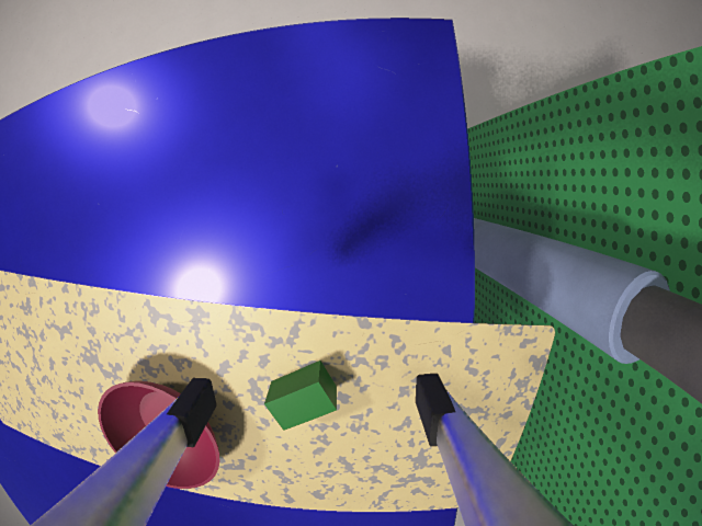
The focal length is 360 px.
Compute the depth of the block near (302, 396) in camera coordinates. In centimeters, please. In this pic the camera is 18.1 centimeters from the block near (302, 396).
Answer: 18.1 centimeters.
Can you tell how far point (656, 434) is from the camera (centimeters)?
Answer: Roughly 21.9 centimeters.
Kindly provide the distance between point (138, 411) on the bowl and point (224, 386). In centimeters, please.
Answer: Roughly 7.5 centimeters.
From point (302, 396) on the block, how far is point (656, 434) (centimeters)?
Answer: Roughly 32.9 centimeters.
